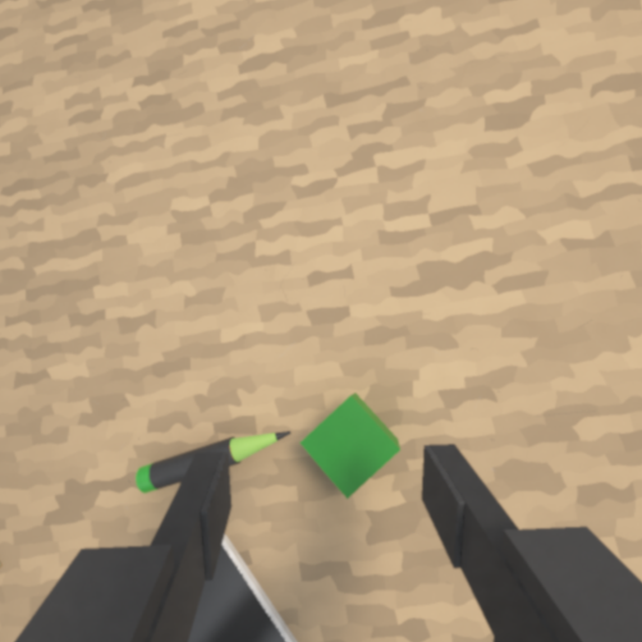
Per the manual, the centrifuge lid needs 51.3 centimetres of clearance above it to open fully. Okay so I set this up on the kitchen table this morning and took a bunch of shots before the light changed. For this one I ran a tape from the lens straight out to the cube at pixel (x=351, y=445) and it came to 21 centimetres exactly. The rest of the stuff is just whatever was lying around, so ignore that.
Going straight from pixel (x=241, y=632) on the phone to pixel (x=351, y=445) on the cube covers 13.7 centimetres.
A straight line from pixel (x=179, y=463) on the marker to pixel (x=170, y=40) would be 31.9 centimetres long.
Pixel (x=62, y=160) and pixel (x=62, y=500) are 25.6 centimetres apart.
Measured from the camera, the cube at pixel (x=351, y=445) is 21 centimetres away.
